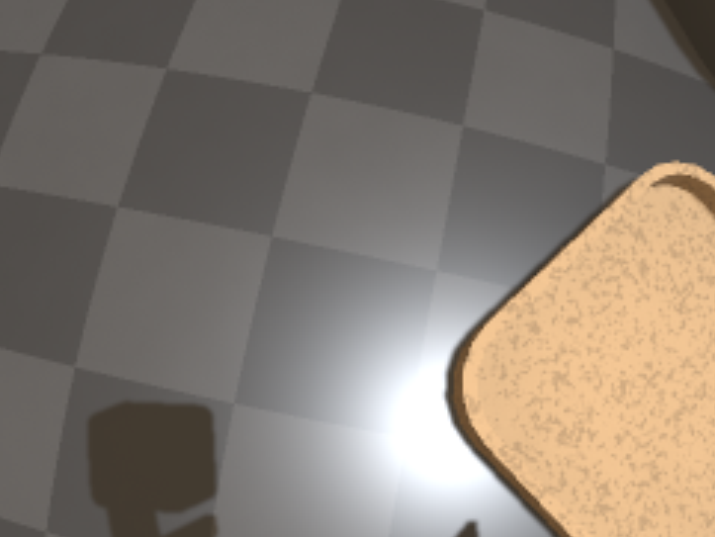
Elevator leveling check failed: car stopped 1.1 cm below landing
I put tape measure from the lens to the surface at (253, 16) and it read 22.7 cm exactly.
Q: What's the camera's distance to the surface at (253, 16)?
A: 22.7 cm
